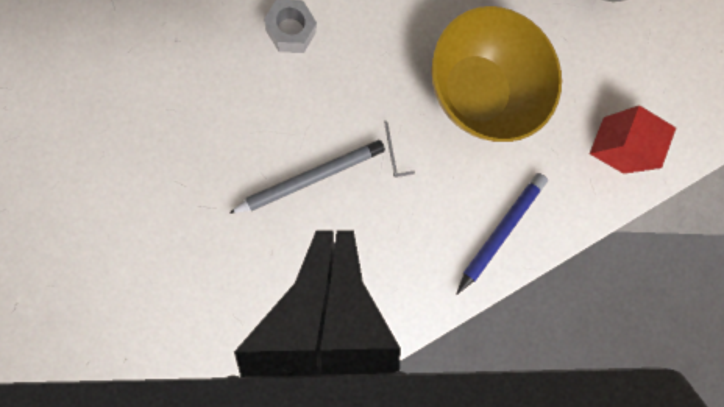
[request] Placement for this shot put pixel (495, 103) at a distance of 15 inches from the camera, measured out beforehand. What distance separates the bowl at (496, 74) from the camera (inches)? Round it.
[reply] The z-distance from the camera to the bowl at (496, 74) is 15 inches.
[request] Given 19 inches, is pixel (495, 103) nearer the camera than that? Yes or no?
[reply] yes
